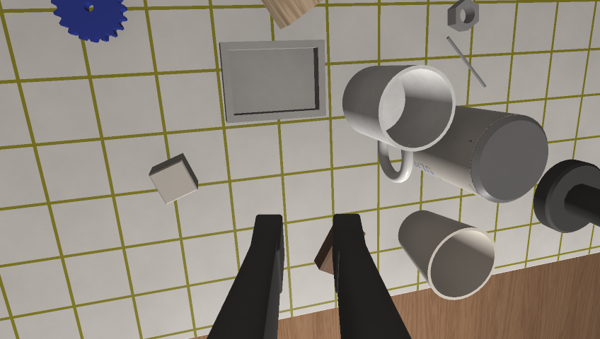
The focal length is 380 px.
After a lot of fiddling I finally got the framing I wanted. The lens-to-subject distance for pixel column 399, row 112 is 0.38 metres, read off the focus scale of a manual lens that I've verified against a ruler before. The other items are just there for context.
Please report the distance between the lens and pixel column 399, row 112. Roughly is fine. 0.38 metres from the camera.
